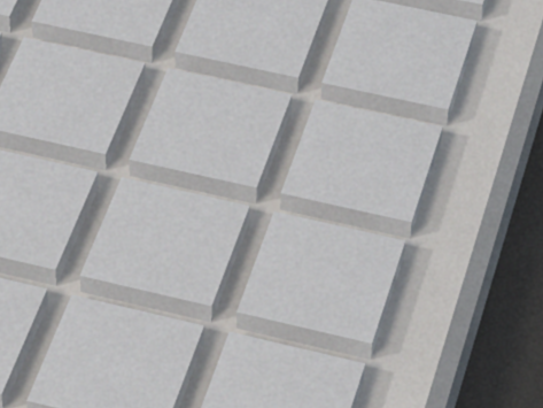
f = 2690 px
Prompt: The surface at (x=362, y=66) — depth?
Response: About 336 millimeters.

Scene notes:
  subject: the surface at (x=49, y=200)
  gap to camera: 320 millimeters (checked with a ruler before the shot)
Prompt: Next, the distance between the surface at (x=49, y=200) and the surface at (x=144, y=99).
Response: About 22 millimeters.

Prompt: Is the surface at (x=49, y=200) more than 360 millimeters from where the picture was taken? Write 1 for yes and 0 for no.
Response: 0

